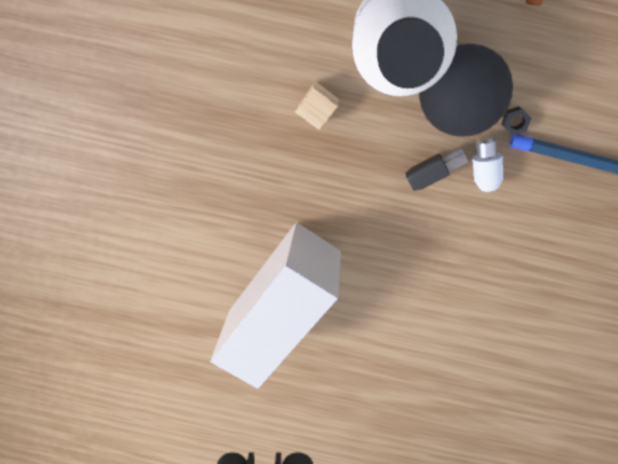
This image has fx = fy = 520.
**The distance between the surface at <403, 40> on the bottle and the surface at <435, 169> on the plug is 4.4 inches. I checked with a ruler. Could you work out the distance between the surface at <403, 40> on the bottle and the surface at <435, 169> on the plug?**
4.4 inches.

